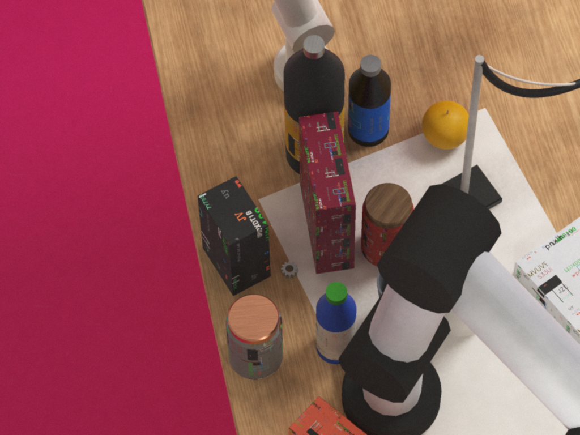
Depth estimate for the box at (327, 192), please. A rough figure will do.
Roughly 3.3m from the viewpoint.
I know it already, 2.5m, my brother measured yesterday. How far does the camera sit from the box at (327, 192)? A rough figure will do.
It's 2.5m away.
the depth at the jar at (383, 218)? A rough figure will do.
The camera is 2.5m from the jar at (383, 218).
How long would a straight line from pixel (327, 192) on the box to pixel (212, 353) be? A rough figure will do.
Straight line: 0.9m.
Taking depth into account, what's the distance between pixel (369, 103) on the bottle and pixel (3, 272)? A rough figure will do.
It comes to 1m.
